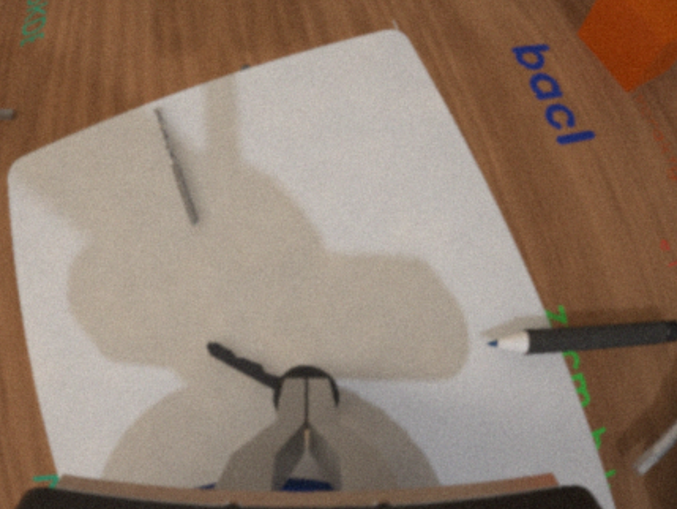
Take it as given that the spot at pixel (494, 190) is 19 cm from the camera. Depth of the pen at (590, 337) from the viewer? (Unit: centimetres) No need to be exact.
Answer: 16 cm
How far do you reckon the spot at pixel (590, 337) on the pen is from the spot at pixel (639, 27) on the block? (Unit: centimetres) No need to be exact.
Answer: 14 cm
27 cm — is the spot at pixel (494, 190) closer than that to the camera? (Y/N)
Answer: Y
